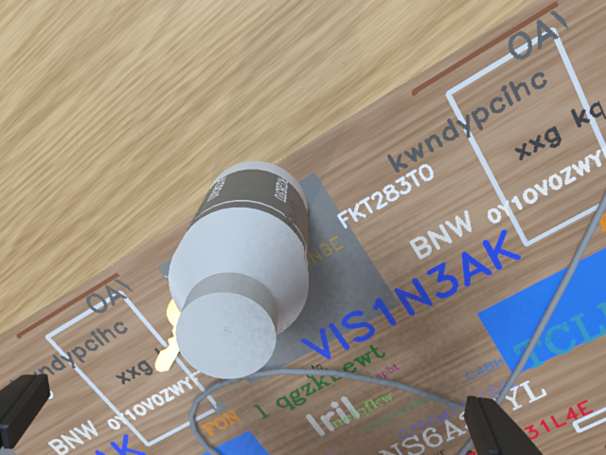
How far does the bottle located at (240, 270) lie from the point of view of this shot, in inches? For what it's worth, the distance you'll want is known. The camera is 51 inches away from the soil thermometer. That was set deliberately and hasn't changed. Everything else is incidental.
6.7
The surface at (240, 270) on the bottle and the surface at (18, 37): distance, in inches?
6.2
